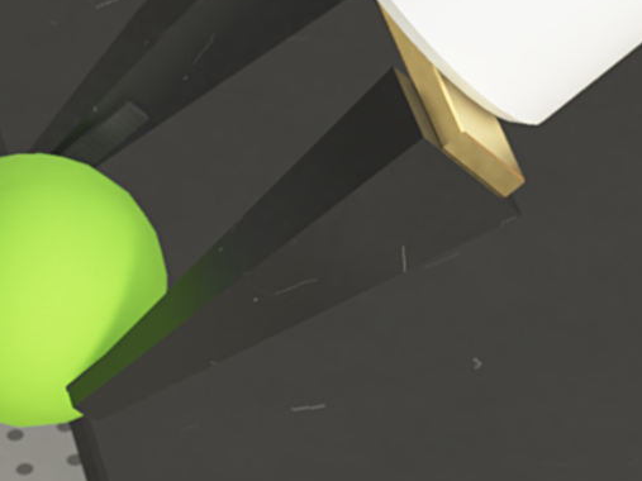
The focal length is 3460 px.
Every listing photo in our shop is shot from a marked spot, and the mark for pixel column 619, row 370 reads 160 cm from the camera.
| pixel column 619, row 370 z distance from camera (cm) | 160 |
